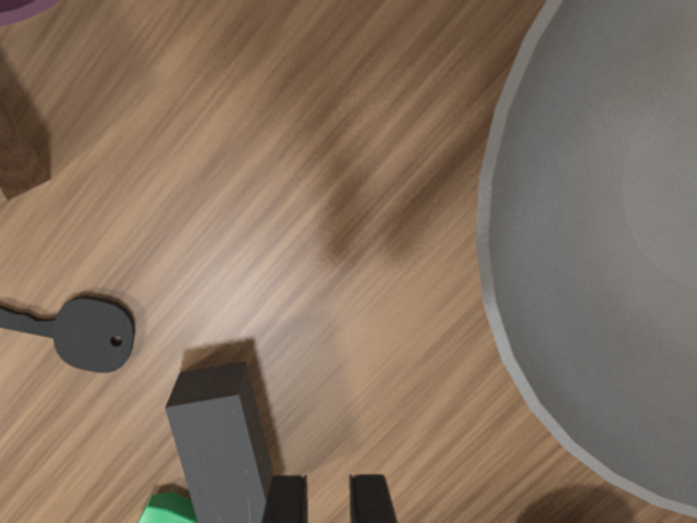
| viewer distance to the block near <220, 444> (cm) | 19.9 |
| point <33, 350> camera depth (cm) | 21.1 |
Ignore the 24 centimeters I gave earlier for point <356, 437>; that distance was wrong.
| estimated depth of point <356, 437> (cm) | 22.7 |
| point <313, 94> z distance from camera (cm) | 19.2 |
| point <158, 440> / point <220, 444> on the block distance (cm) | 3.7 |
